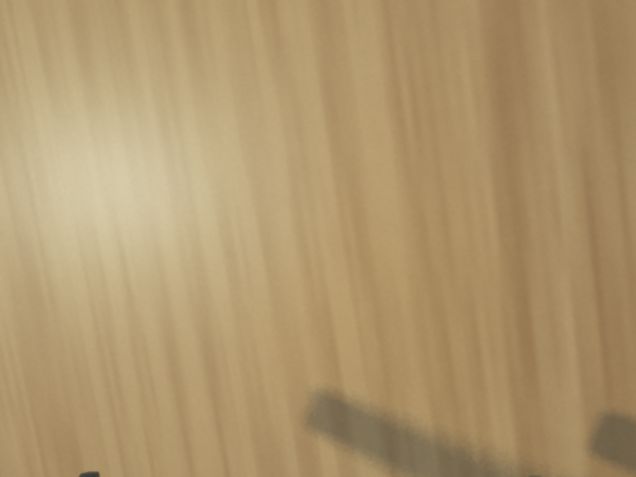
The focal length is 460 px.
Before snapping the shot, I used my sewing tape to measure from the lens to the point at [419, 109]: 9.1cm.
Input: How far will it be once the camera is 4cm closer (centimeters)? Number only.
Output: 5.1
